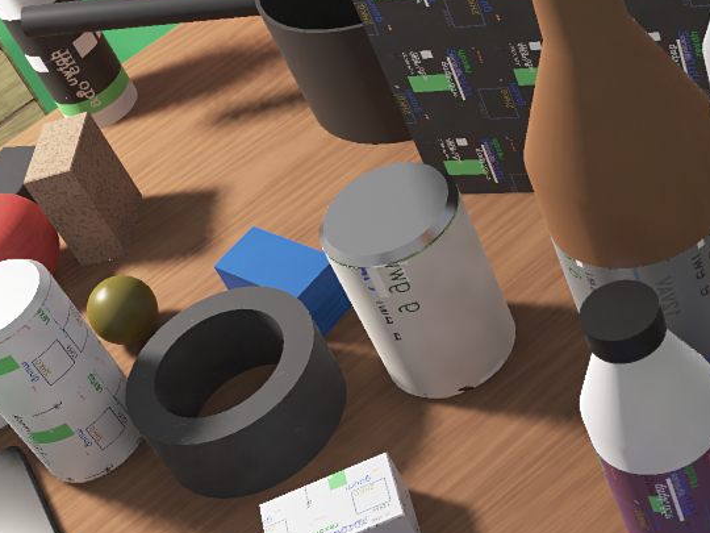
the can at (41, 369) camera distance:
70 centimeters
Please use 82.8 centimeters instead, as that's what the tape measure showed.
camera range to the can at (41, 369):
82.8 centimeters
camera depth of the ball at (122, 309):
95.2 centimeters
